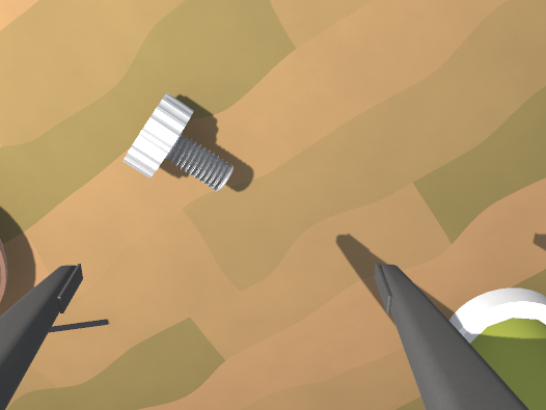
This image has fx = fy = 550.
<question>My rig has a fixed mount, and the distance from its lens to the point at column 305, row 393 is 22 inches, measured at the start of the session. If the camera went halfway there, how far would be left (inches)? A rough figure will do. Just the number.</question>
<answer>11</answer>
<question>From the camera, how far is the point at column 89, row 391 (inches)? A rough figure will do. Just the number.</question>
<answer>22</answer>
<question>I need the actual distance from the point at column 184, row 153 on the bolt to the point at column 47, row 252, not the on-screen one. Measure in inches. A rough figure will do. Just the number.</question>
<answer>7</answer>
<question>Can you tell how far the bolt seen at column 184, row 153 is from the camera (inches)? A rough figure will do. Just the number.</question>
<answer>16</answer>
